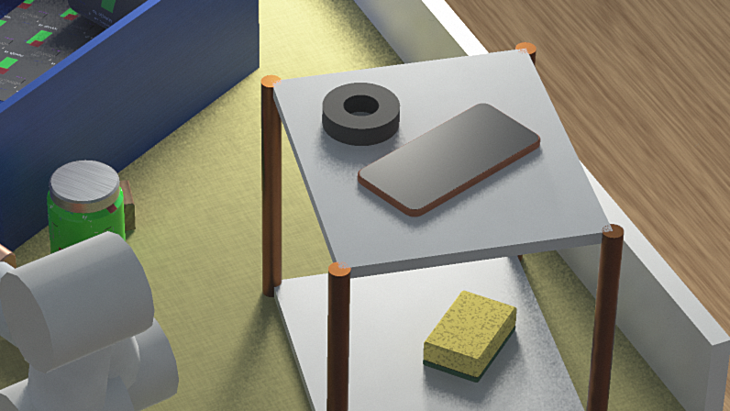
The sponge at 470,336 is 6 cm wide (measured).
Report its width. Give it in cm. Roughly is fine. 6
